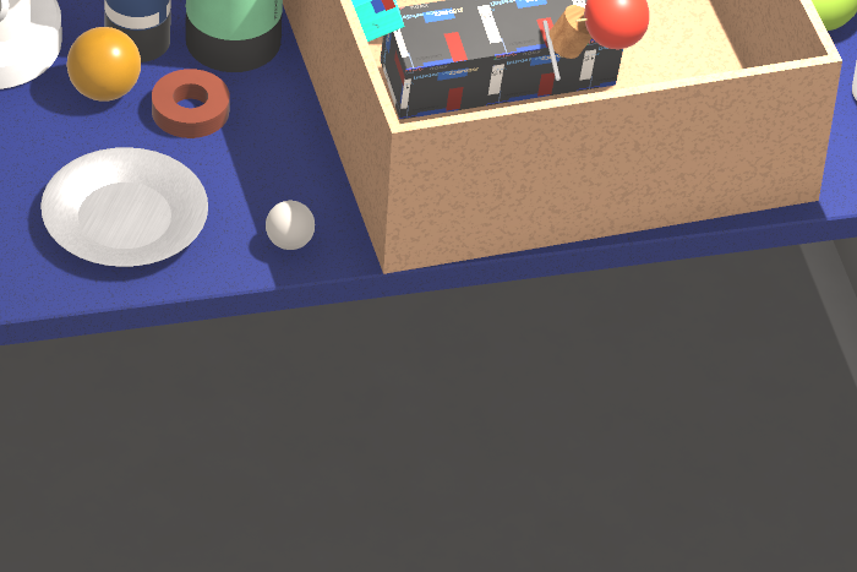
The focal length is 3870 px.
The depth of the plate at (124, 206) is 11.1 ft.
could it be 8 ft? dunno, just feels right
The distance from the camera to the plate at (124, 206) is 11.1 ft.
